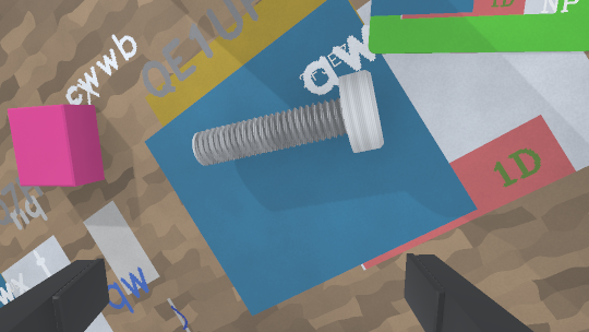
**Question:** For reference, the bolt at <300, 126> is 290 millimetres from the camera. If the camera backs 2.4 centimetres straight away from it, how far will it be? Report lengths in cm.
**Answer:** Going by the figure you gave, it's 31.4 centimetres.

